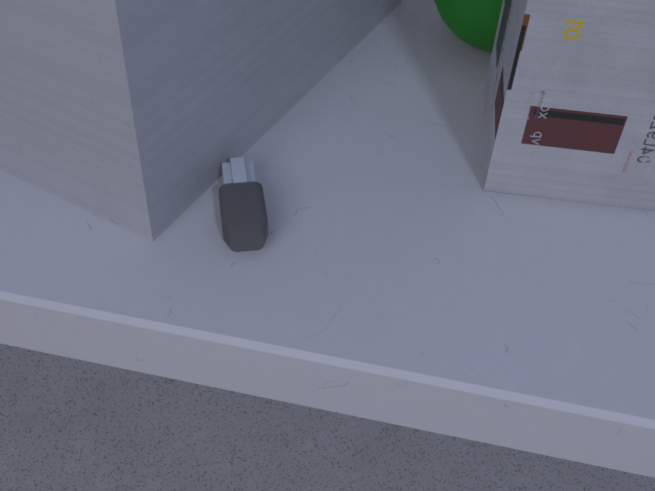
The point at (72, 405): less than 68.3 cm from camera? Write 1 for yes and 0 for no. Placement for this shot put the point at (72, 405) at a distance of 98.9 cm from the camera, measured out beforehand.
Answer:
0
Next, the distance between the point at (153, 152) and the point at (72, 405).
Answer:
Straight line: 80.8 cm.
